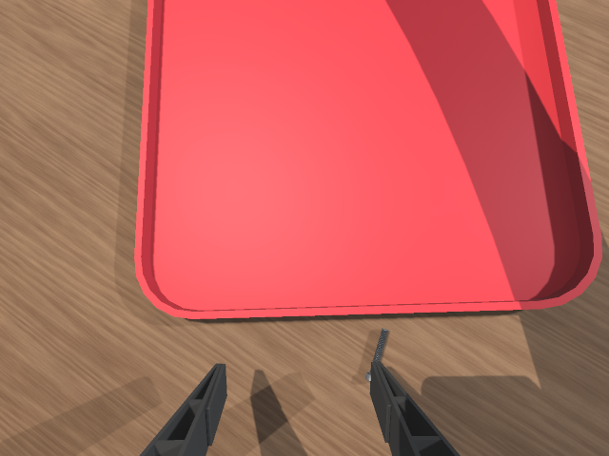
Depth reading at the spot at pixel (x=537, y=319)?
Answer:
The spot at pixel (x=537, y=319) sits about 17.3 centimetres away.
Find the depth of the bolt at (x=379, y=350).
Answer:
The camera is 17.3 centimetres from the bolt at (x=379, y=350).
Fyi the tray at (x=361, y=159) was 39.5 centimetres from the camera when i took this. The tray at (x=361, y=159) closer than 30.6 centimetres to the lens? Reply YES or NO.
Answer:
NO
